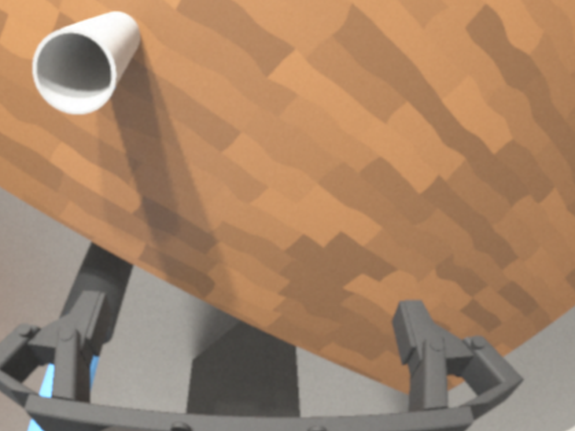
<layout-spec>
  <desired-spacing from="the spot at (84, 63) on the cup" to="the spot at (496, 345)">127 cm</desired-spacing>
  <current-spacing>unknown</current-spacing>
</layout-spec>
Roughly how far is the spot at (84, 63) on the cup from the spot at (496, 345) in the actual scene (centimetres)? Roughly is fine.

Approx. 78 cm

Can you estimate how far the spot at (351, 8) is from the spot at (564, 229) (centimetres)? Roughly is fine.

Approx. 45 cm

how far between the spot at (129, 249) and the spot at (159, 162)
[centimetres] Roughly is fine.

Approx. 14 cm

